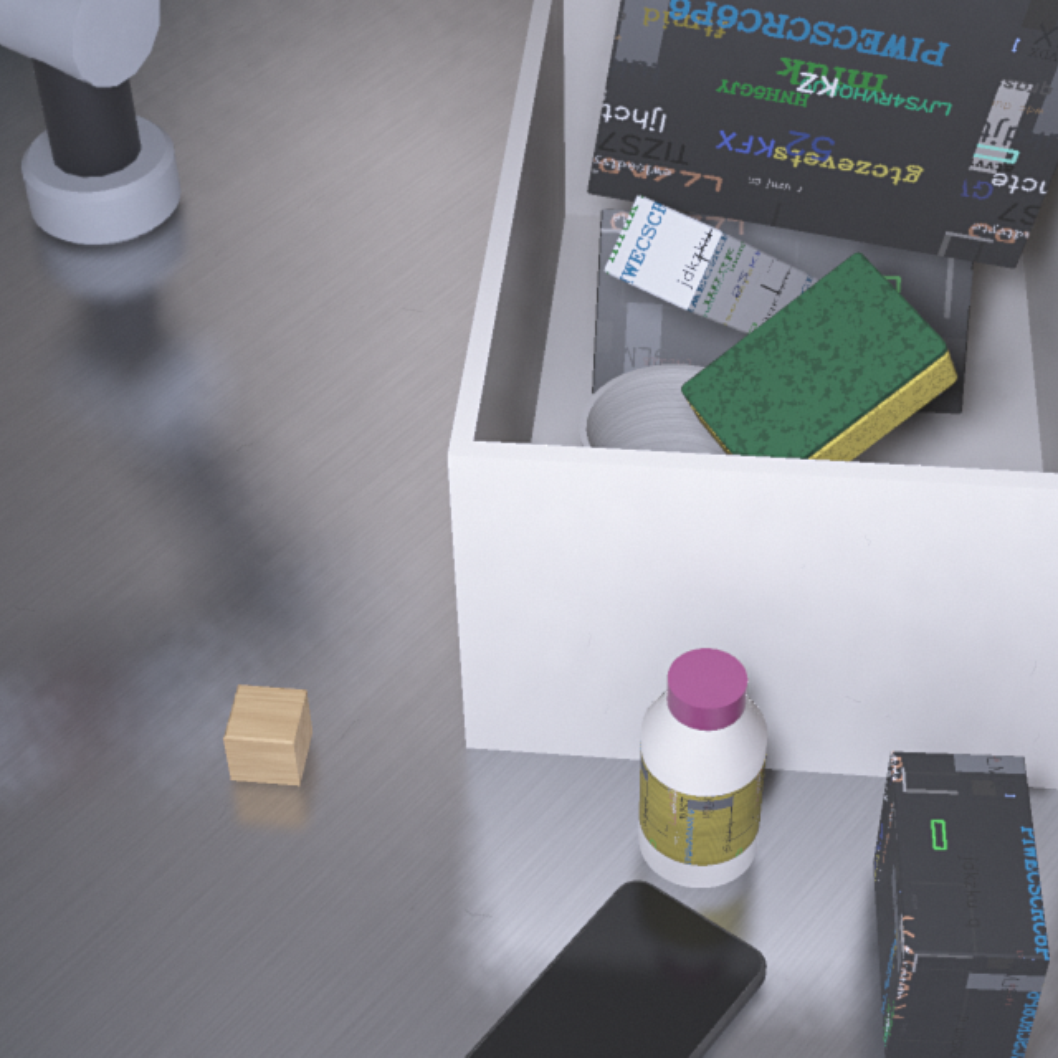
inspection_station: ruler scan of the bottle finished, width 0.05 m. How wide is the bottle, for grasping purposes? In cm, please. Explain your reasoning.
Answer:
Actual size ≈ 5.0 cm (given)
There's nothing to calculate: the width is 5.0 cm.
